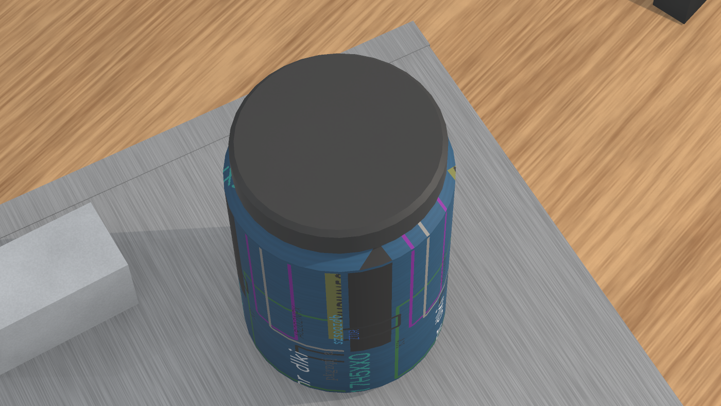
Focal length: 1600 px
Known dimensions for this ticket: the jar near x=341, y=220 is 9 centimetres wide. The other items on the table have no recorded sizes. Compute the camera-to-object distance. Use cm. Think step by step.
Actual size ~ 9.0 cm, as given
Edge pixels: (229, 216), (451, 229)
Size in pixels = sqrt((451 - 229)**2 + (229 - 216)**2) = 222 px
Distance = focal length * actual size / size in pixels = 1600 * 9.0 / 222 = 64.9 cm
